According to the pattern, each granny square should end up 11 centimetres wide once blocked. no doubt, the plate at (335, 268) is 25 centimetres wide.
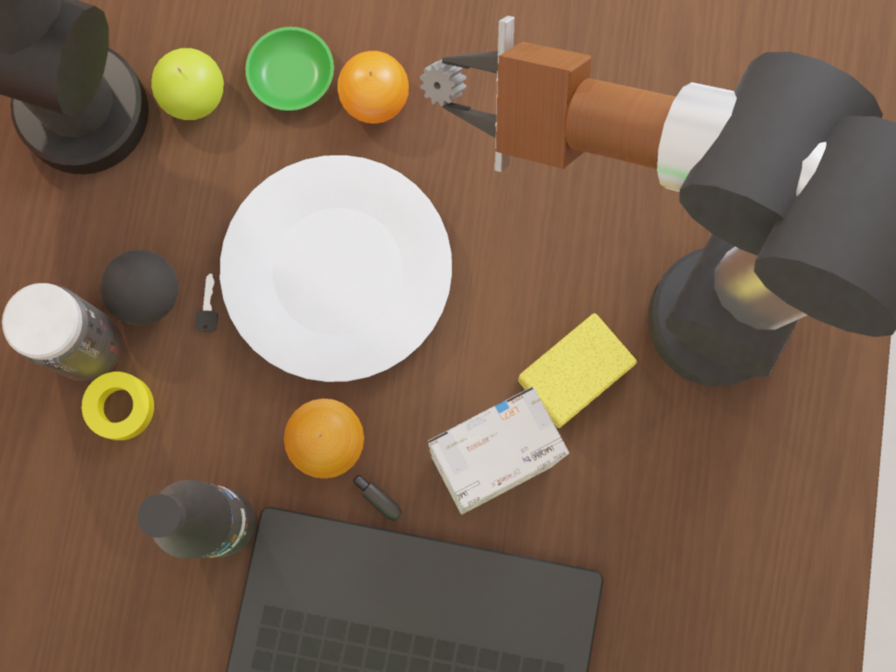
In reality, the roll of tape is 7.7 centimetres wide.
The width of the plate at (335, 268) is 25 centimetres.
